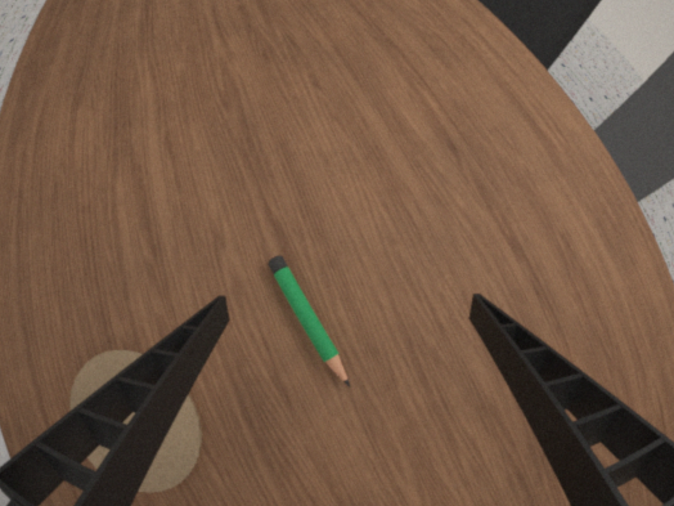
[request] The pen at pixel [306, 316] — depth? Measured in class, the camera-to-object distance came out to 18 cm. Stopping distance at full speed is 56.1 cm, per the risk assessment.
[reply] It's 18 cm, as stated.
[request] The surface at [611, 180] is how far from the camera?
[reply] 28.7 cm from the camera.
